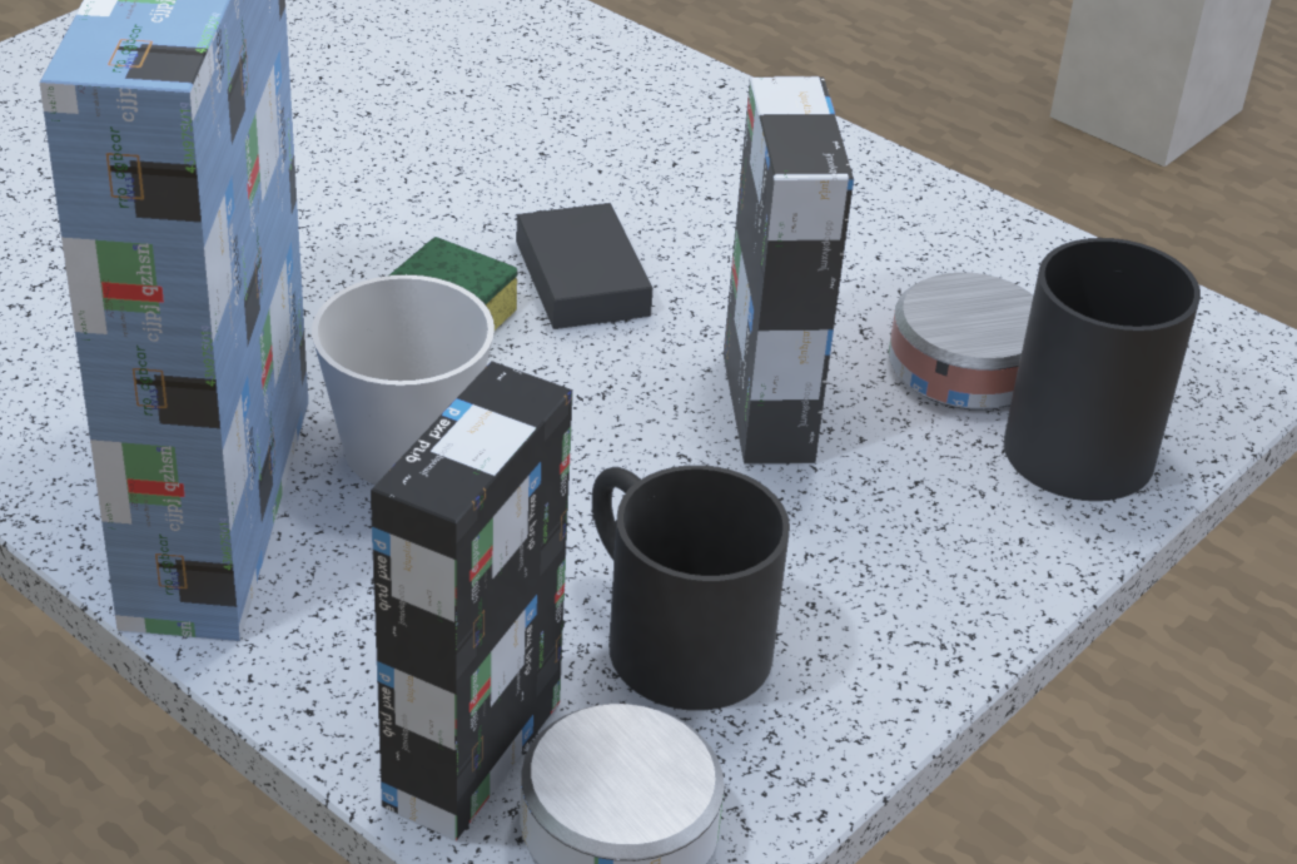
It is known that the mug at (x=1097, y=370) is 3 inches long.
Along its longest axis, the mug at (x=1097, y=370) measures 3 inches.
